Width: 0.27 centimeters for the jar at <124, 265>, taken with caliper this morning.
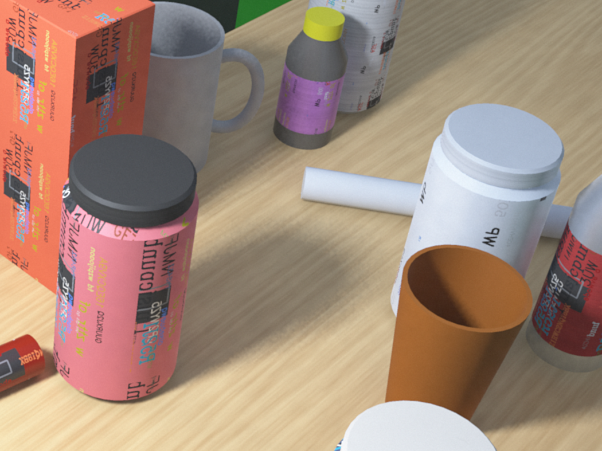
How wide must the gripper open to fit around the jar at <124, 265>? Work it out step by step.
0.27 centimeters can't be right, so I'll go by the picture.
Distance ≈ 71.9 cm
Edge pixels: (58, 259), (188, 275)
Apparent size = √((188 - 58)² + (275 - 259)²) = 131 px
Focal length ≈ 1250 px
Physical size = distance · apparent size / focal length = 71.9 · 131 / 1250 = 7.5 cm
